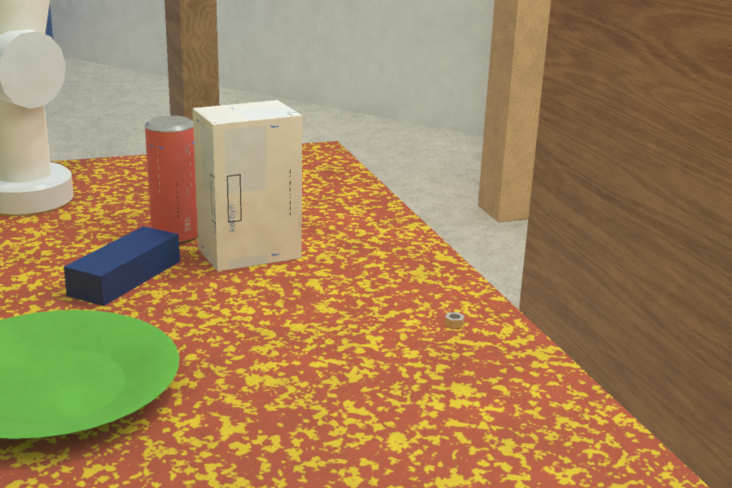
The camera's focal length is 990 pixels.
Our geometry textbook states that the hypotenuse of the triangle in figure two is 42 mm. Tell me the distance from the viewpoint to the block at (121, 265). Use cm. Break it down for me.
Real size ≈ 13.4 cm
Endpoints: (66, 295), (178, 238)
Size in pixels = √((178 − 66)² + (295 − 238)²) = 126 px
Distance = focal length × real size ÷ size in pixels = 990 × 13.4 ÷ 126 = 105.3 cm
